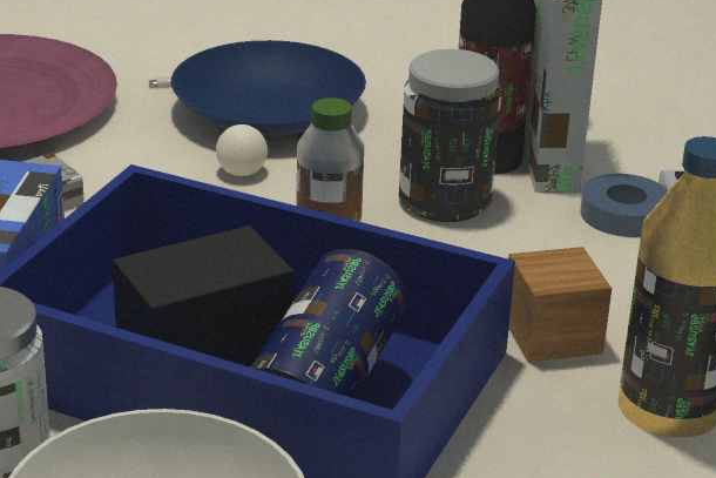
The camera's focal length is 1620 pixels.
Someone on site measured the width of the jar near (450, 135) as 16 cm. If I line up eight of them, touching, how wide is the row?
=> 128 cm.
